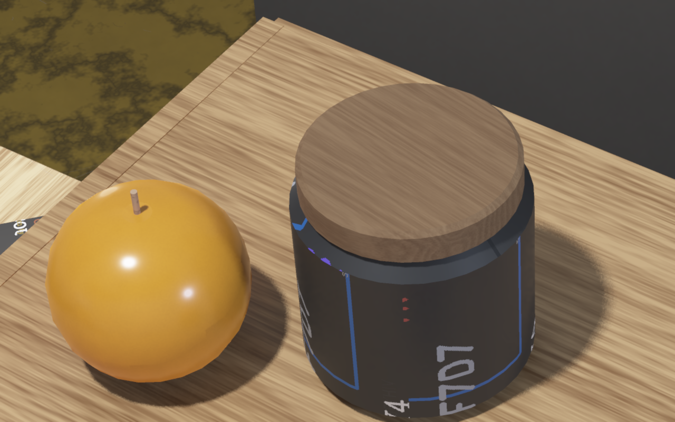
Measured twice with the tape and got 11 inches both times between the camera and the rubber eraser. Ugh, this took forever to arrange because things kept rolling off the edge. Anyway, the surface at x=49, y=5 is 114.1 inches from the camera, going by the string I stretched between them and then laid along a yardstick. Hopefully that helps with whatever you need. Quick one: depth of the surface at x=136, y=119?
107.4 inches

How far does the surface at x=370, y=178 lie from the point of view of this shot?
30.6 inches

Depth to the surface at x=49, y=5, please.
114.1 inches

